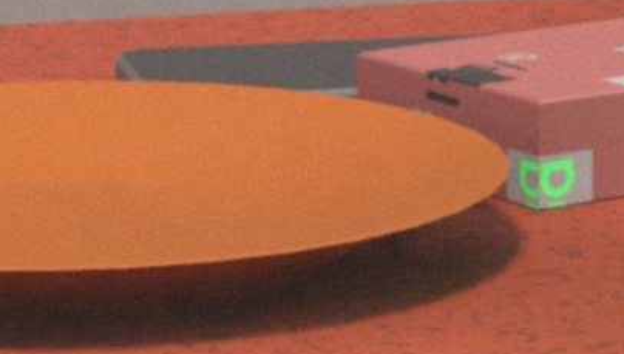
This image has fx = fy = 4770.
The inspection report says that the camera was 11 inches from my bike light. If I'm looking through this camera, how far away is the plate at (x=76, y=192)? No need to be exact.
45 inches

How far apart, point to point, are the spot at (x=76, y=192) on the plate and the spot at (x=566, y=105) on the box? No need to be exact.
5 inches

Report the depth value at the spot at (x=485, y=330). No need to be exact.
40 inches

